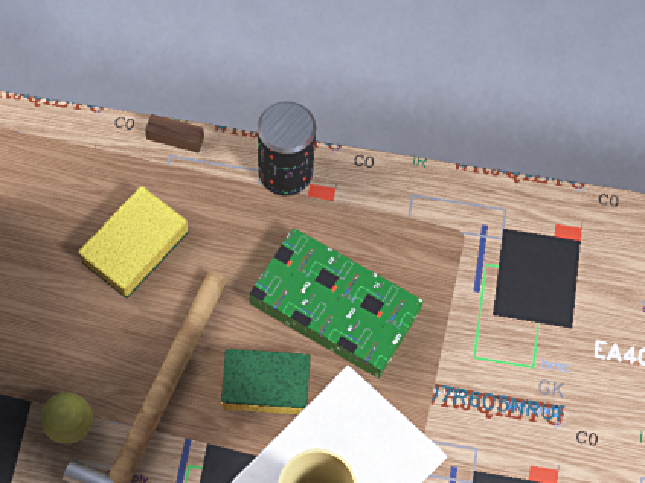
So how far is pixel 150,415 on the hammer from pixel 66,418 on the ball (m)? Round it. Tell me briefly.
0.1 meters

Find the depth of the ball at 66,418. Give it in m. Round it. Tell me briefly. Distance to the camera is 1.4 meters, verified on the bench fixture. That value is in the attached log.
No need to estimate: it's 1.4 meters.

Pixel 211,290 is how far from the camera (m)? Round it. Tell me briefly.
It's 1.5 meters away.

